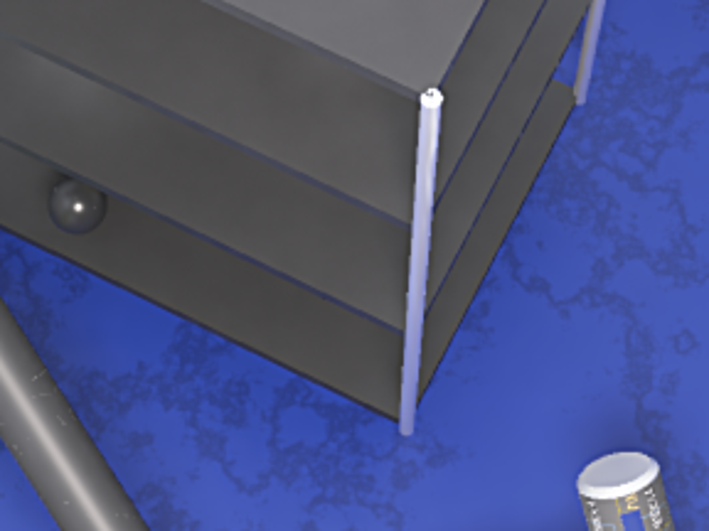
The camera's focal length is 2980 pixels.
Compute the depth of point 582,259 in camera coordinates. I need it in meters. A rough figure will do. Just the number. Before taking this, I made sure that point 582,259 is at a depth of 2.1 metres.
2.1
